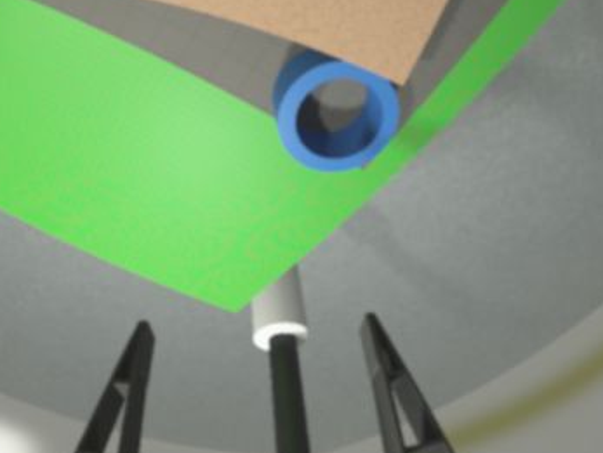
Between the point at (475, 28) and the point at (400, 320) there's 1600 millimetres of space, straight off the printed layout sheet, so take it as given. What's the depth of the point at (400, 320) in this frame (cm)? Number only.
167.4

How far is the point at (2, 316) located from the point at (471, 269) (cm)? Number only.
215.8

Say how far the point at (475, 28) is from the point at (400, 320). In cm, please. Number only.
160

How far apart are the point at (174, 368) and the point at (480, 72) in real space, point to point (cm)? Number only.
189.6

